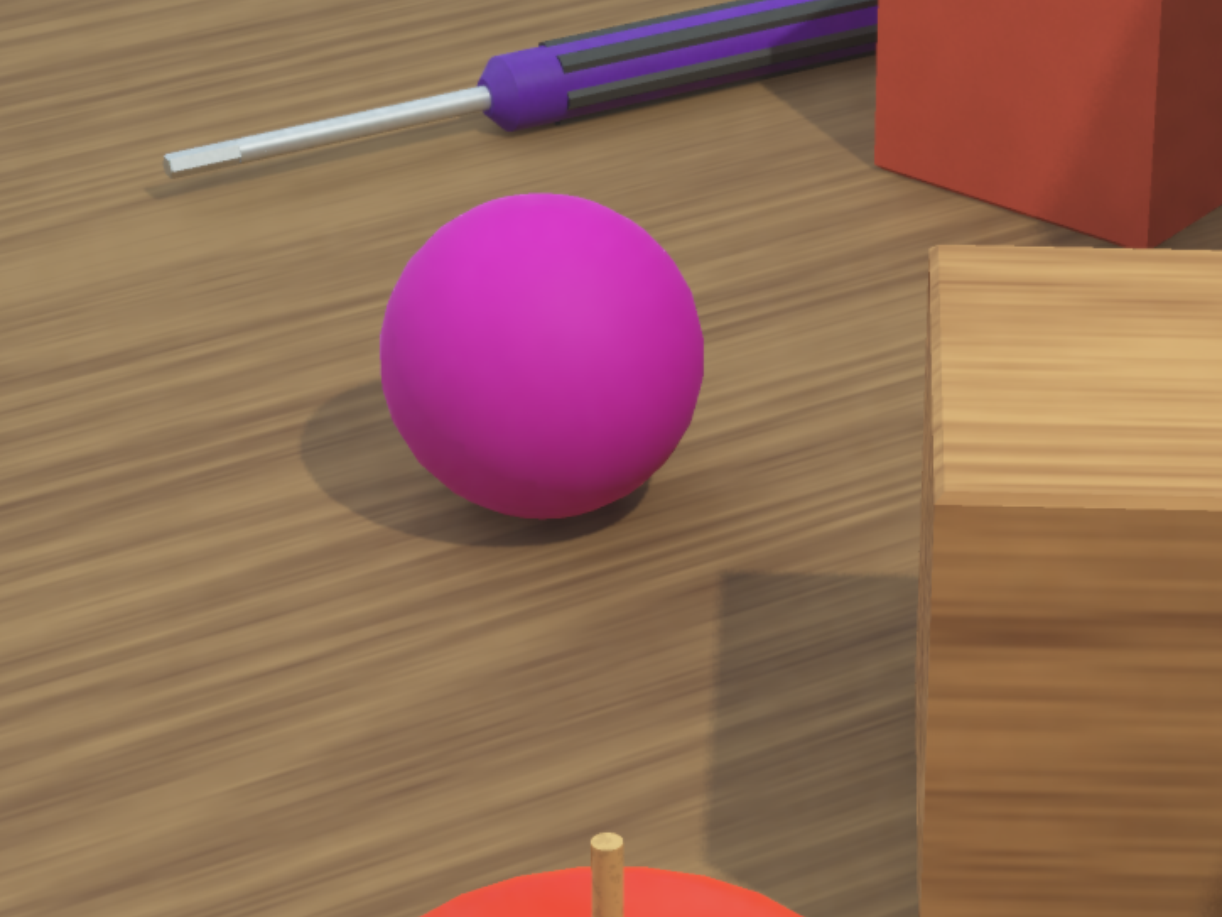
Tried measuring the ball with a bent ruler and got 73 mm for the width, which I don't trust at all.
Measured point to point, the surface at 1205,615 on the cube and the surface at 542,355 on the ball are 107 mm apart.
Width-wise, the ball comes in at 37 mm.
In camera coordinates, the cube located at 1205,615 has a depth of 424 mm.
